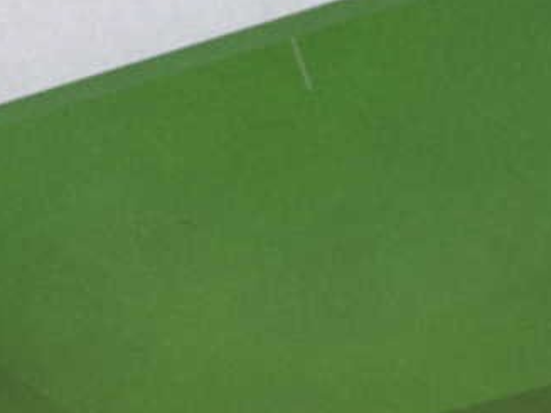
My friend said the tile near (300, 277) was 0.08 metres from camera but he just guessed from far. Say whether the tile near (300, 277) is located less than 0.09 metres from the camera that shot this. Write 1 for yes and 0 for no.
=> 0
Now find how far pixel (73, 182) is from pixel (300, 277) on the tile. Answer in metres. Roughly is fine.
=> 0.03 metres
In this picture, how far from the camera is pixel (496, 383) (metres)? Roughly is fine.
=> 0.12 metres
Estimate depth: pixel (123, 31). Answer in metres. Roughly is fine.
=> 0.09 metres
